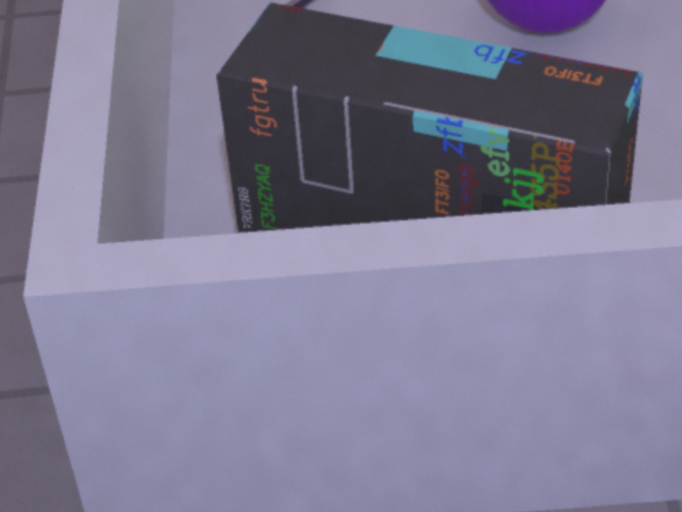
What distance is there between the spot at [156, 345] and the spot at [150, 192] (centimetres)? 9.2cm
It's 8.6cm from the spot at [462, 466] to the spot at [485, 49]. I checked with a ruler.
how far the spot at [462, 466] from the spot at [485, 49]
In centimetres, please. 8.6cm
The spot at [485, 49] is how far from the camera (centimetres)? 31.6cm
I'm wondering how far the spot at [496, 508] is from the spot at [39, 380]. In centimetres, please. 11.2cm
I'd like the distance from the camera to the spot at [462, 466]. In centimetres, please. 31cm
